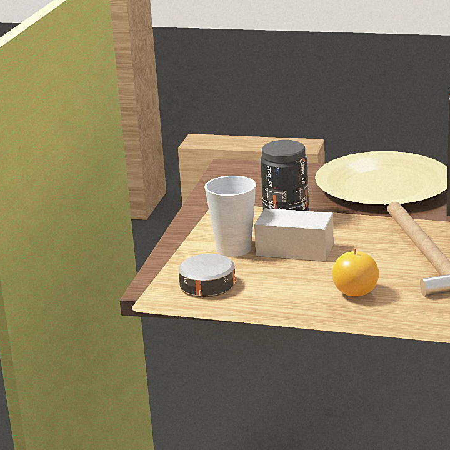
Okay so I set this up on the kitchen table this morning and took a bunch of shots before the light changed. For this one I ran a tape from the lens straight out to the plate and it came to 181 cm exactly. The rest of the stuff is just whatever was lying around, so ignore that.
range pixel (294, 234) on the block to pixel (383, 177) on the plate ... 29 cm
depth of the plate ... 181 cm
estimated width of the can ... 7 cm
